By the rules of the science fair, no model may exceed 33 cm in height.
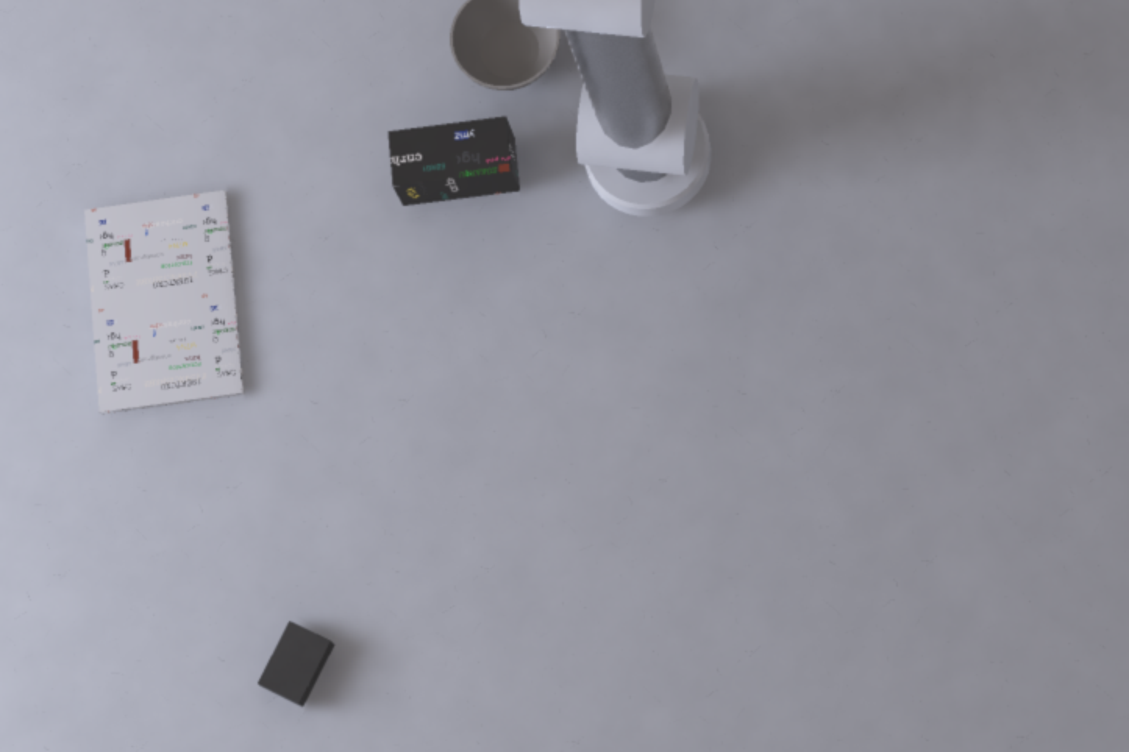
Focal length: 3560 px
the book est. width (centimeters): 15
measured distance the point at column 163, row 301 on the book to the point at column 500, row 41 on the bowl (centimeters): 46
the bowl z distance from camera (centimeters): 385
